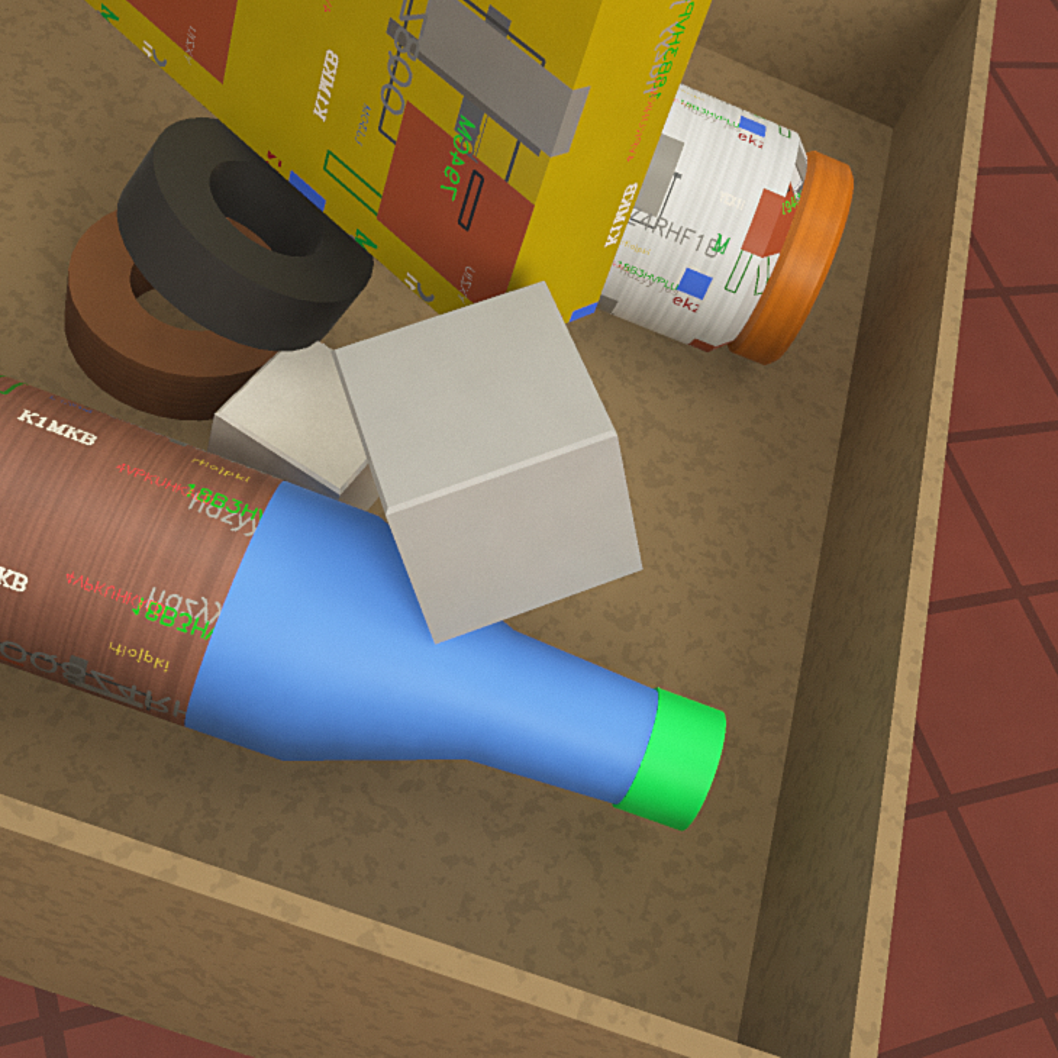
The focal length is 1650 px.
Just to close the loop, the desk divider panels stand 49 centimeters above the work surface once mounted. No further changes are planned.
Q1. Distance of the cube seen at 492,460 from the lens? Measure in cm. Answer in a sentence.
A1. Relative to the camera, the cube seen at 492,460 sits at a depth of 33.3 centimeters.

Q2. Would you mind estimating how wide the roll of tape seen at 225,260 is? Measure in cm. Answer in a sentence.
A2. The physical width of the roll of tape seen at 225,260 comes out to 5.8 centimeters.

